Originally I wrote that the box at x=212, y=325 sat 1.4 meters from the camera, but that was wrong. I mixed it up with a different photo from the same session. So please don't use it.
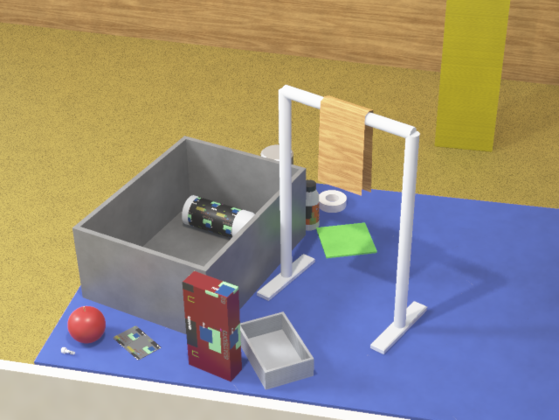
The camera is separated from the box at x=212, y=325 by 1.8 meters.
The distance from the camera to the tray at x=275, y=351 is 1.9 meters.
